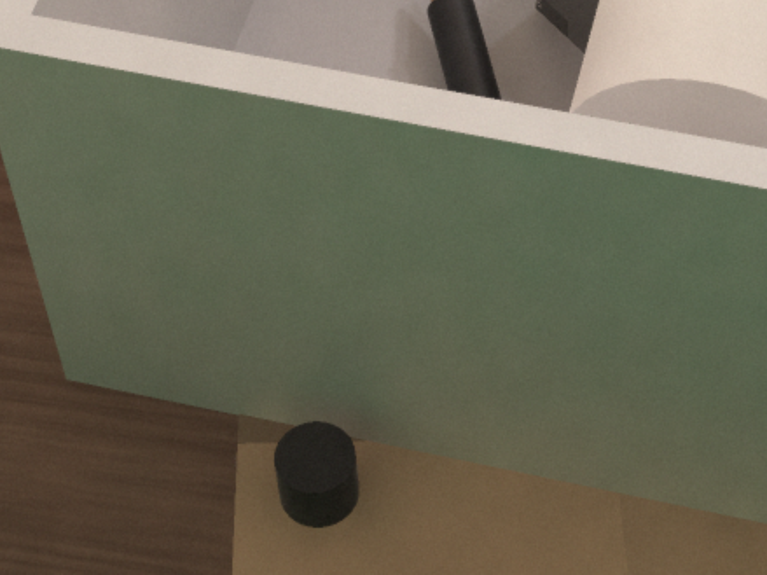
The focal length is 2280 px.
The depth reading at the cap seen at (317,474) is 491 millimeters.
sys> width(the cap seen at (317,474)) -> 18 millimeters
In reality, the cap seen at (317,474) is 18 millimeters wide.
